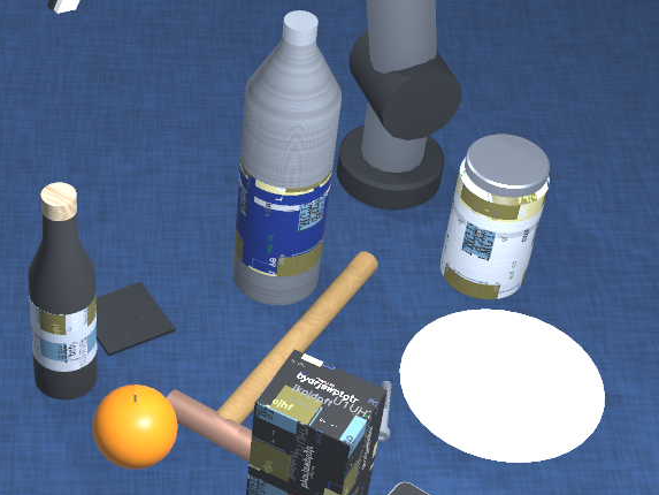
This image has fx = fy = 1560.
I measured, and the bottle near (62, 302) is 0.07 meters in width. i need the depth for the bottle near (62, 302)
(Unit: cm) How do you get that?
Real size ≈ 7.0 cm, as given
Opposite edges: (28, 292), (94, 289)
Size in pixels = sqrt((94 - 28)^2 + (292 - 289)^2) = 66 px
Depth = focal length * real size / size in pixels = 1560 * 7.0 / 66 = 165.5 cm
